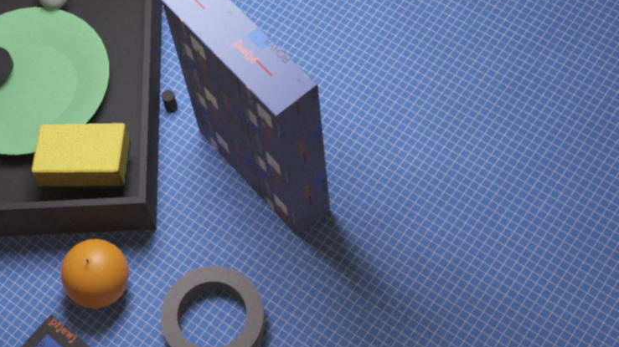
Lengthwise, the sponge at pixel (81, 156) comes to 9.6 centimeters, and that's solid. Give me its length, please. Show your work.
True size ≈ 9.6 cm (as stated)
Answer: 9.6 cm
